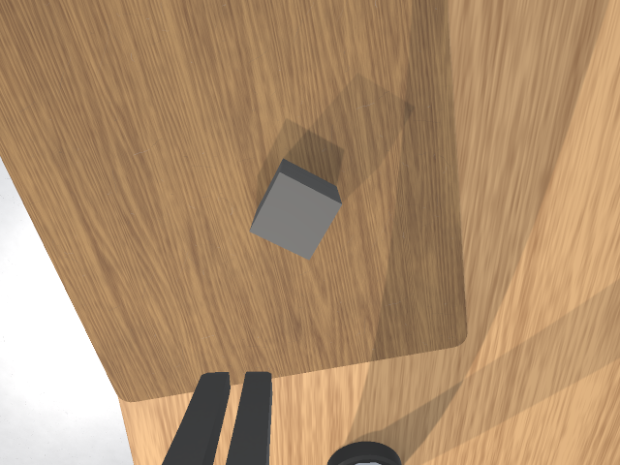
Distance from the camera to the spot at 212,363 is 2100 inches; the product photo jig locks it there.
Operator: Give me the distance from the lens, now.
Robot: About 16.1 inches, going by the photo. Is 2100 inches a typo?
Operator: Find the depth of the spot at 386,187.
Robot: 13.5 inches
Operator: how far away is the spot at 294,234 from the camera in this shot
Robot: 11.9 inches
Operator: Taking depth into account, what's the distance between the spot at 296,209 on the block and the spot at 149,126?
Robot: 5.6 inches
